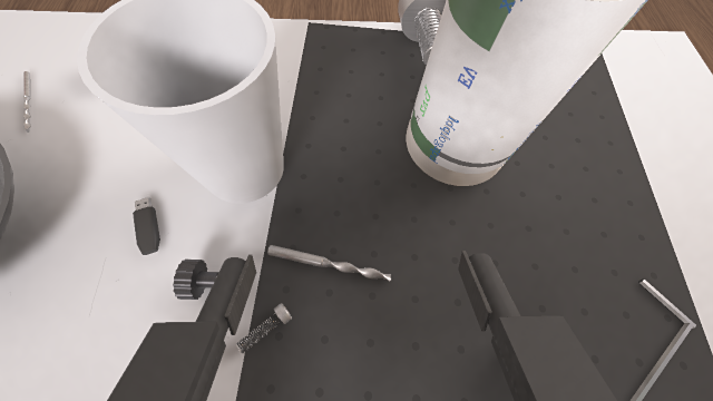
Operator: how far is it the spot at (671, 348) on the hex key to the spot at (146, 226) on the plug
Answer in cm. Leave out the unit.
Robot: 27.6
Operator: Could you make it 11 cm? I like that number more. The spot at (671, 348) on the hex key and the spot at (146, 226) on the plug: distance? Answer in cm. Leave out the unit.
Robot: 27.6
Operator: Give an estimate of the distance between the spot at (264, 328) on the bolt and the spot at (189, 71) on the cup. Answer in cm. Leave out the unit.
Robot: 12.9
